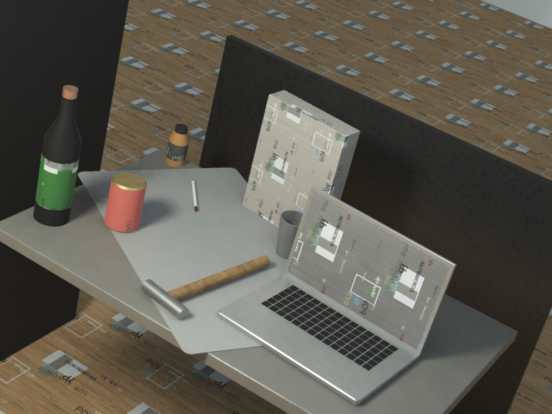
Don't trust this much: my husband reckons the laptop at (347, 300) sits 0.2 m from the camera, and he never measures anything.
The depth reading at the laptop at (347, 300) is 2.32 m.
